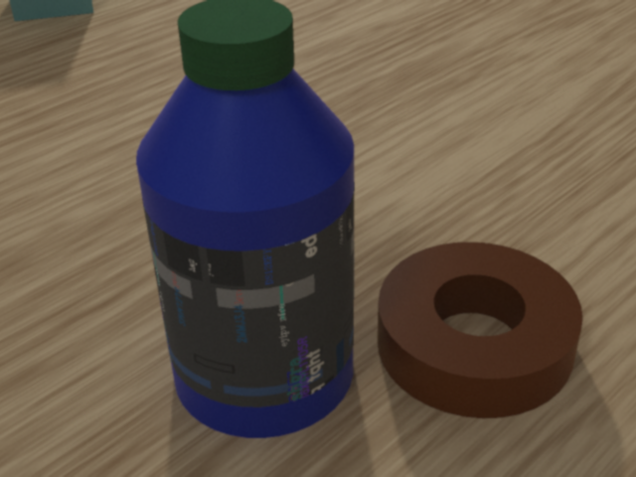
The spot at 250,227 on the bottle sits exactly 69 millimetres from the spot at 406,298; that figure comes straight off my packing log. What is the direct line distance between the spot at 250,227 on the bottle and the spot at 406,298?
The spot at 250,227 on the bottle and the spot at 406,298 are 69 millimetres apart.
